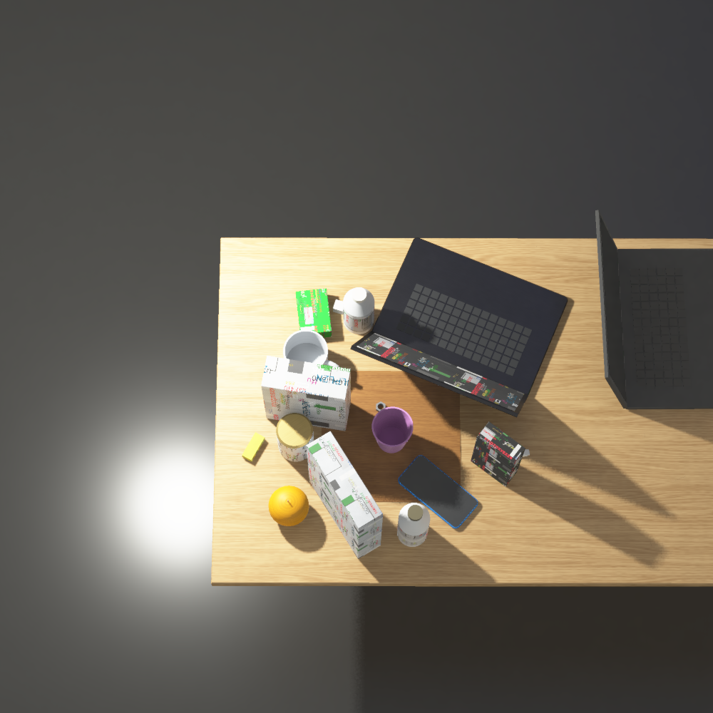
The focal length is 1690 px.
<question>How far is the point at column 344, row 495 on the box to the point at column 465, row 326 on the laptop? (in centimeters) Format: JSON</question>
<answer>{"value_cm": 56}</answer>
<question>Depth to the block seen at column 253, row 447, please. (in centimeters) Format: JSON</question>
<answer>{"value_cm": 347}</answer>
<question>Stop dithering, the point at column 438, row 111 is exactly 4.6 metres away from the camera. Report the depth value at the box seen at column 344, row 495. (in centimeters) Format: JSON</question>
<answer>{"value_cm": 316}</answer>
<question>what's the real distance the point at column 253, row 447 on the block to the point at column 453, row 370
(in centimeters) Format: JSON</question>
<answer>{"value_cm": 44}</answer>
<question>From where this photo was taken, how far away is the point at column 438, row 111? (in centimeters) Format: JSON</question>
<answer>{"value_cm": 460}</answer>
